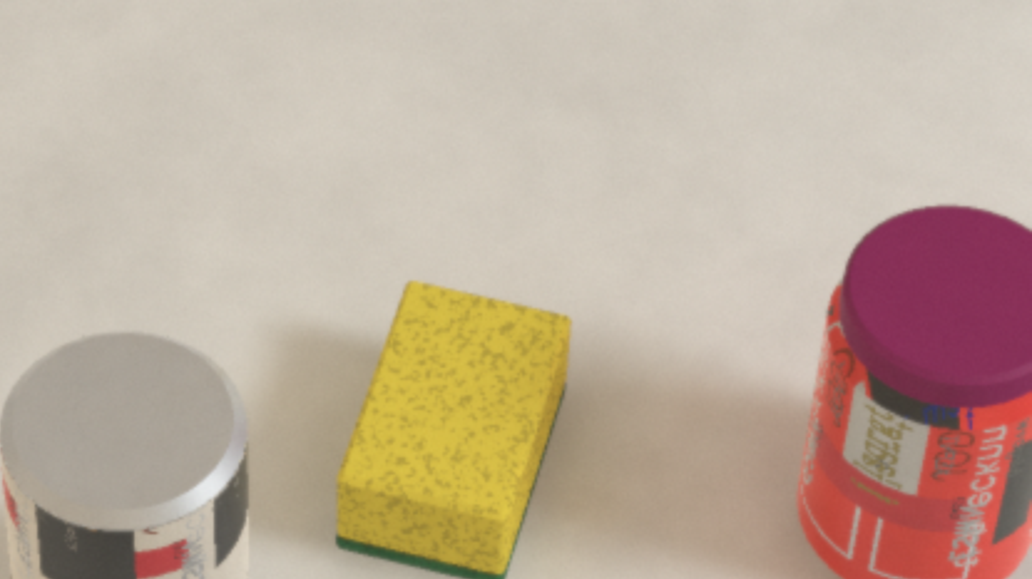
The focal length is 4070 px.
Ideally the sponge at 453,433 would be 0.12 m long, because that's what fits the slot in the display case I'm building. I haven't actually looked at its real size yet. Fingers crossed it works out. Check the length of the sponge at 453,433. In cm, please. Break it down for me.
Distance ≈ 131.5 cm
Endpoints: (409, 565), (494, 299)
Size in pixels = √((494 − 409)² + (565 − 299)²) = 279 px
Actual size = distance × size in pixels ÷ focal length = 131.5 × 279 ÷ 4070 = 9.0 cm
